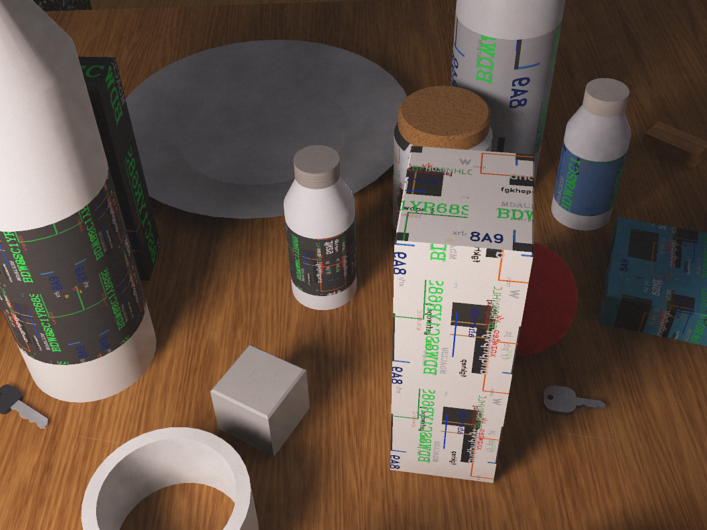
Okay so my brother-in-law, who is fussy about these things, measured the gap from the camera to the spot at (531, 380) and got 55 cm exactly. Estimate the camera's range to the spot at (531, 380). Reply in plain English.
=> No need to estimate: it's 55 cm.
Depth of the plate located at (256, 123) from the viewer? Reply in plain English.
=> 75 cm from the camera.
